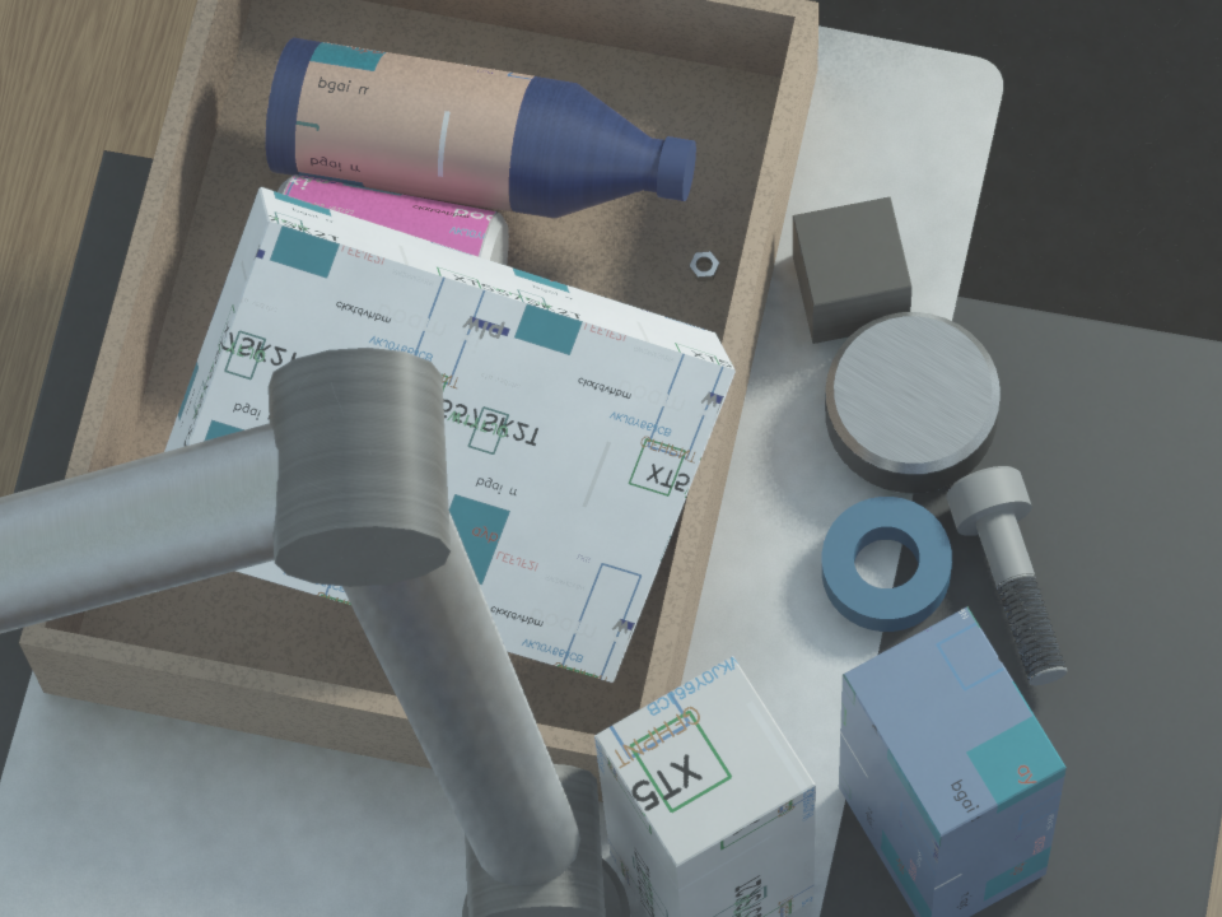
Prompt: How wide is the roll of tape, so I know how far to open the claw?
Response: 0.06 meters

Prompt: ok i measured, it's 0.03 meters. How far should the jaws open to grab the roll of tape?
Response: 0.03 meters

